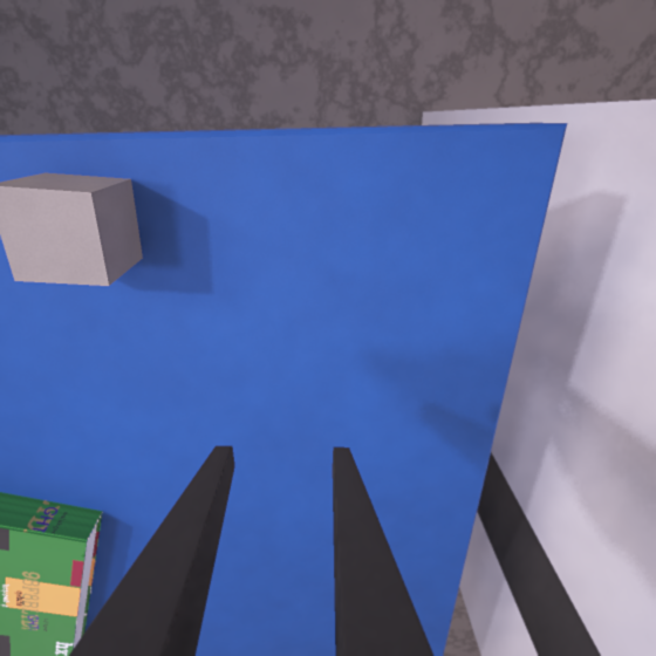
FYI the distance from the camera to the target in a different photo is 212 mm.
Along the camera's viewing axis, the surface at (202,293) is 184 mm out.
